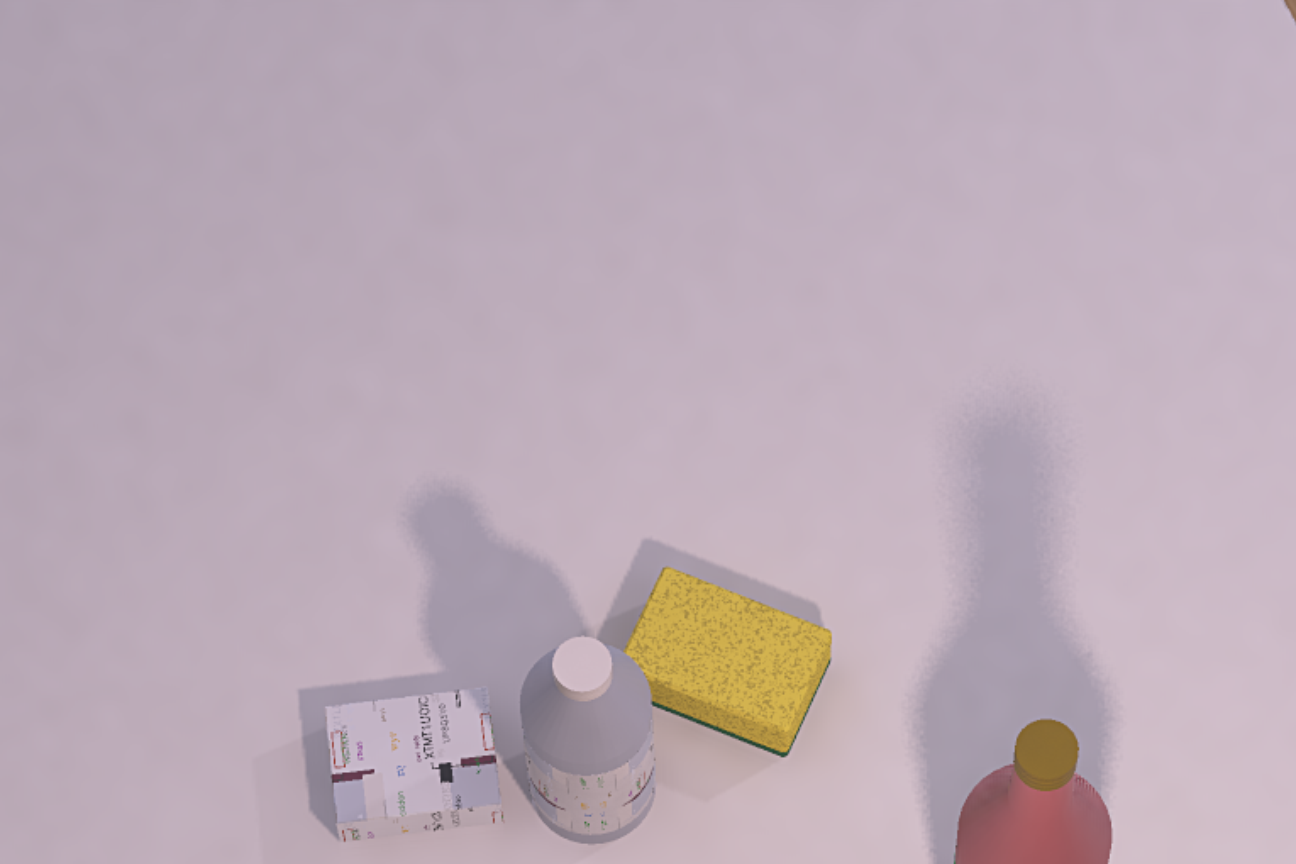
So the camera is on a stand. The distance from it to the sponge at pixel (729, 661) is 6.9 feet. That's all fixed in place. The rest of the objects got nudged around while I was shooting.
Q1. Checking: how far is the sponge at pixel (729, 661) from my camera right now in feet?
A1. 6.9 feet

